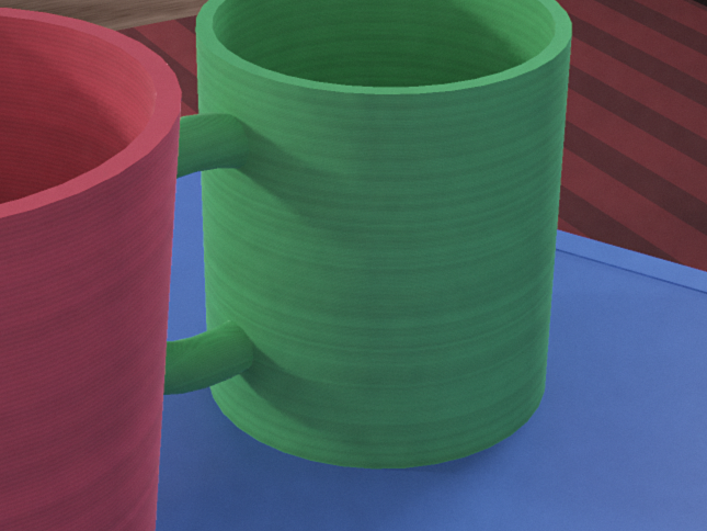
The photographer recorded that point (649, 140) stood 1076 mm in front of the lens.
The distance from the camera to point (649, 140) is 1076 mm.
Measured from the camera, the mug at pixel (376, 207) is 381 mm away.
